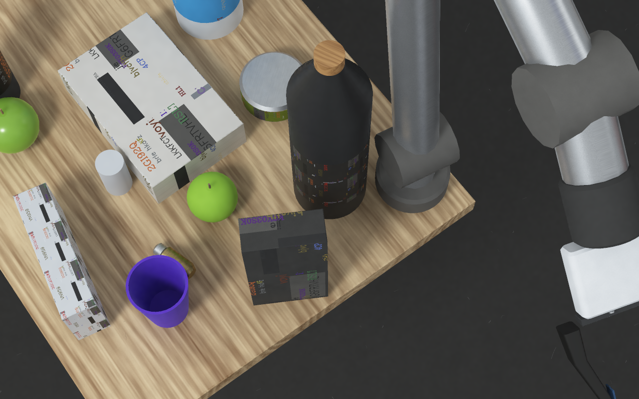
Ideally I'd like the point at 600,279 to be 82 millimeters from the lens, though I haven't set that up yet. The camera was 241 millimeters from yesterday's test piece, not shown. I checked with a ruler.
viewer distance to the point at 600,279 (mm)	854
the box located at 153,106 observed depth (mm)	1285
